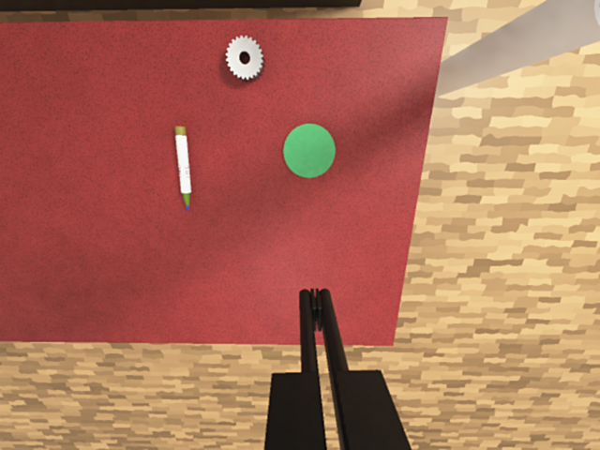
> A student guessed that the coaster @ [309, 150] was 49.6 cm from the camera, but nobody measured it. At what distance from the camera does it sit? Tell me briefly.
Maybe 38.7 cm.
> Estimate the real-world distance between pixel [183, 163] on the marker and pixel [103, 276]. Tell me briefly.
Roughly 30.8 cm.
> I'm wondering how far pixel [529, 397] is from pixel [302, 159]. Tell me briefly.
Straight line: 235.5 cm.
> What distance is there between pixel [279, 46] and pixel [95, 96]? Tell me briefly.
Looks like 30.1 cm.
